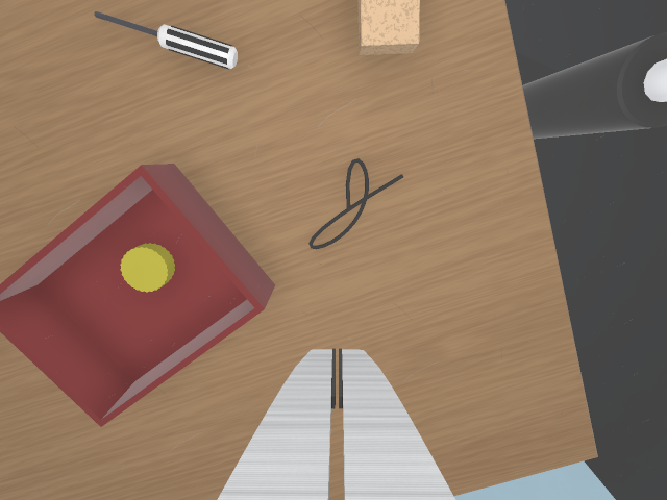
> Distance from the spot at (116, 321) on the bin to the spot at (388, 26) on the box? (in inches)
approx 18 in
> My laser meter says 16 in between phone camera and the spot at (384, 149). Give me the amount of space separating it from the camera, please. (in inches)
Using the given value, 16 in.
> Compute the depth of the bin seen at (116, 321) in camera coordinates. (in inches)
18 in.
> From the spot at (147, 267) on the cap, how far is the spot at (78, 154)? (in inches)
Straight line: 6 in.
